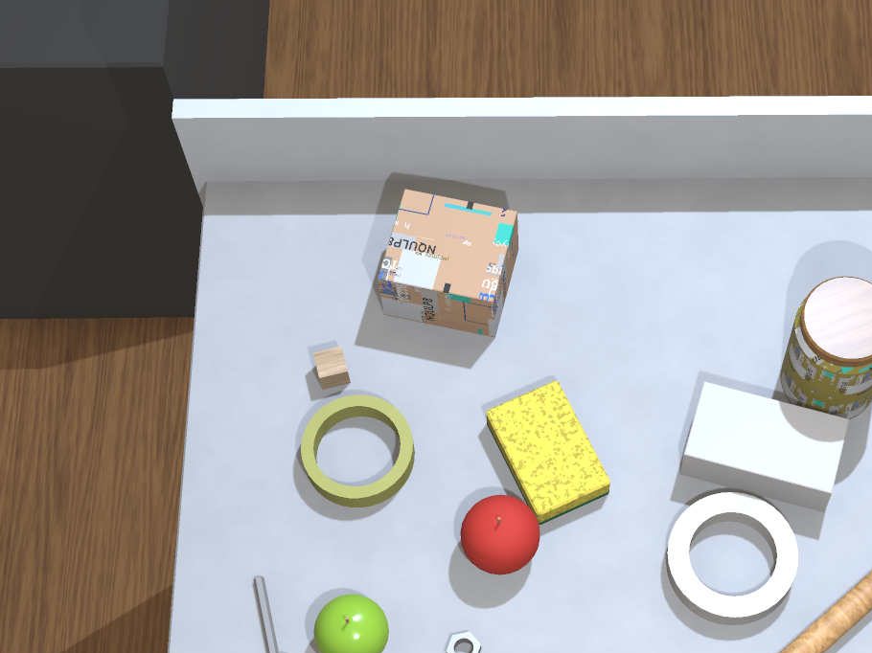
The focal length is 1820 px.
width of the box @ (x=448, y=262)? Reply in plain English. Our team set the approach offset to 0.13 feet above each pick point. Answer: It's about 0.4 feet across.
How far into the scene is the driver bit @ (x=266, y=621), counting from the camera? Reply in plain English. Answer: Roughly 5.1 feet.
